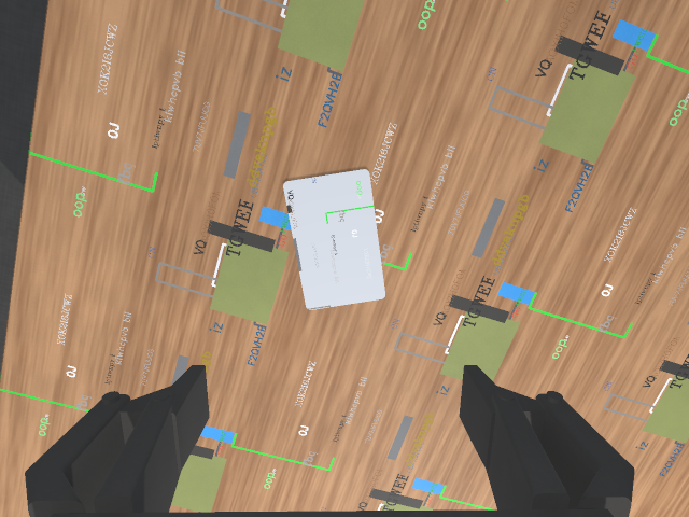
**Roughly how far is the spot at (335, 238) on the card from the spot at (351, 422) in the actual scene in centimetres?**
13.8

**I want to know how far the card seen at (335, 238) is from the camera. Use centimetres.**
25.1

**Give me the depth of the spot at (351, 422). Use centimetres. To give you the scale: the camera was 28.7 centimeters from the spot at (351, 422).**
28.7

